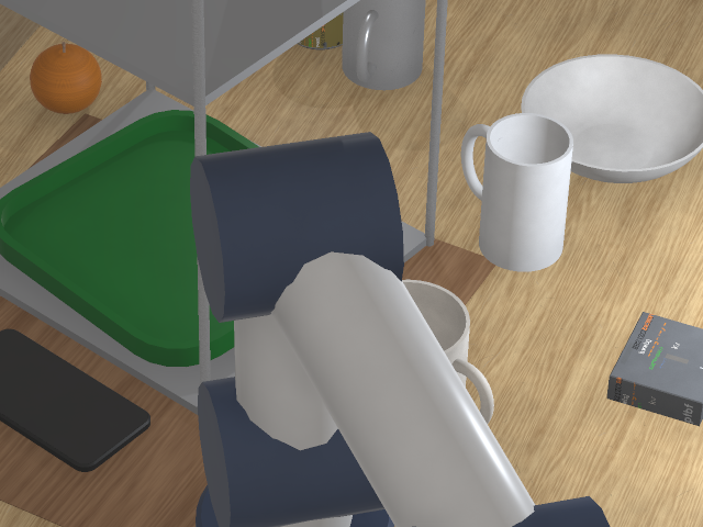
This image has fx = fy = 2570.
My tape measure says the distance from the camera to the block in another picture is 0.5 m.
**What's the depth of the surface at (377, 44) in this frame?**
around 2.26 m

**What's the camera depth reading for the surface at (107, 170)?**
around 2.18 m

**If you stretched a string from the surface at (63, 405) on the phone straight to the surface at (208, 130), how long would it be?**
around 0.35 m

